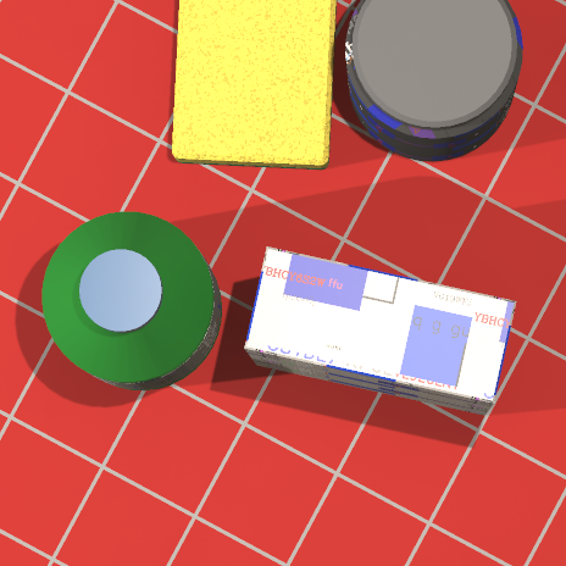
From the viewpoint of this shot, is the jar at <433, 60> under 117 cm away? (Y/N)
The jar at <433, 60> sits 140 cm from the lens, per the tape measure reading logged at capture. N
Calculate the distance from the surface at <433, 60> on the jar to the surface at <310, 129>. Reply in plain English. Straight line: 9 cm.
